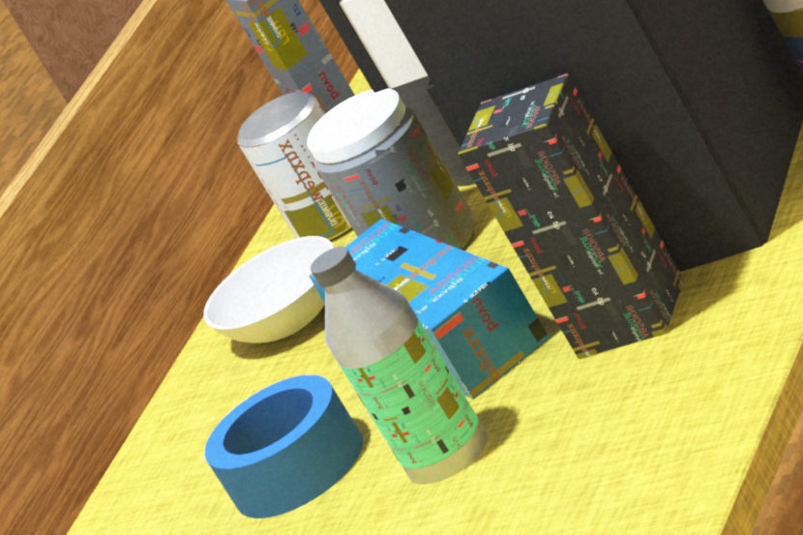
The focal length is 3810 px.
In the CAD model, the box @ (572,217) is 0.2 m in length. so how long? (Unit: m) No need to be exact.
0.2 m
